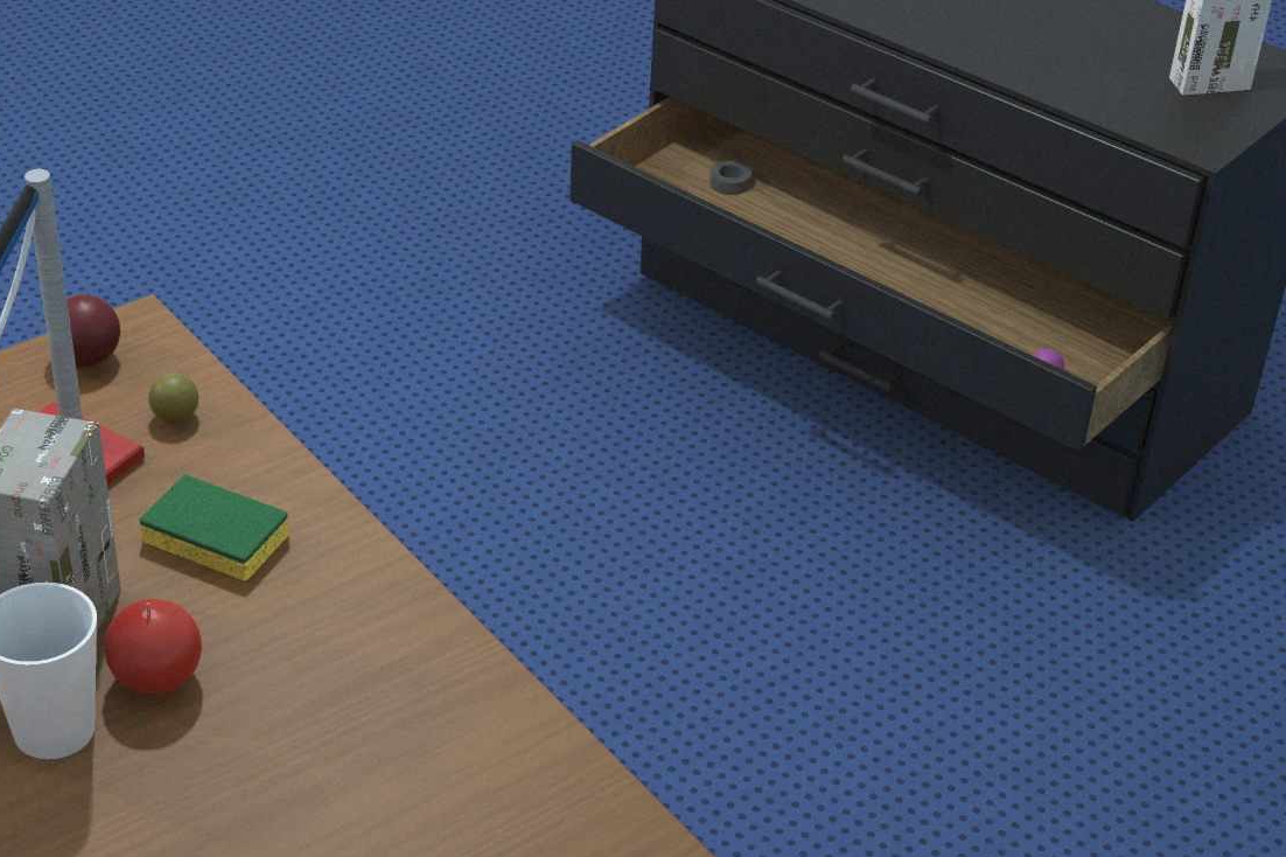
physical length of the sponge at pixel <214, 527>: 11 centimetres.
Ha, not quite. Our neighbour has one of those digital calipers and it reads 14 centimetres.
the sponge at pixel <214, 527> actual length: 14 centimetres.
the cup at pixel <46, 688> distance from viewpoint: 214 centimetres.
